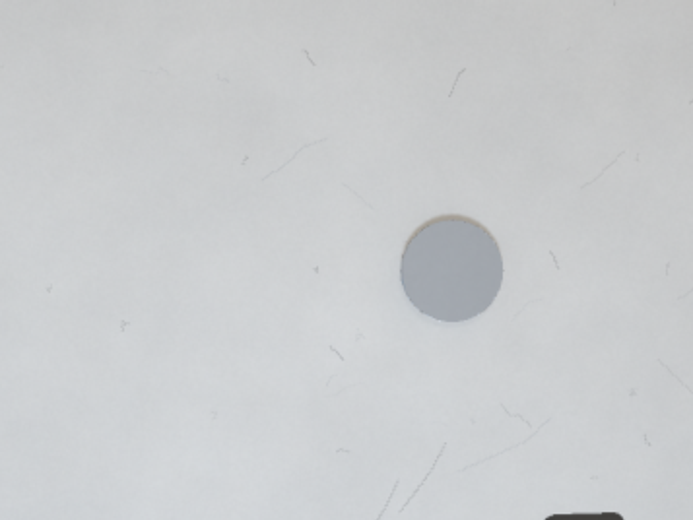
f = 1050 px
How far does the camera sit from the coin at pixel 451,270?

The range from the camera to the coin at pixel 451,270 is 26.4cm.

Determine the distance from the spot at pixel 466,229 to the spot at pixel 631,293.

The spot at pixel 466,229 and the spot at pixel 631,293 are 4.5cm apart.

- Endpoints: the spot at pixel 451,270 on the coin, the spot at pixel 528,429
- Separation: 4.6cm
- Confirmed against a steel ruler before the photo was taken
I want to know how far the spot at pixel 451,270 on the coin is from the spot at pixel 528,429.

The distance from the spot at pixel 451,270 on the coin to the spot at pixel 528,429 is 4.6cm.

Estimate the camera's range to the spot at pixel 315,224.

Relative to the camera, the spot at pixel 315,224 sits at a depth of 26.9cm.

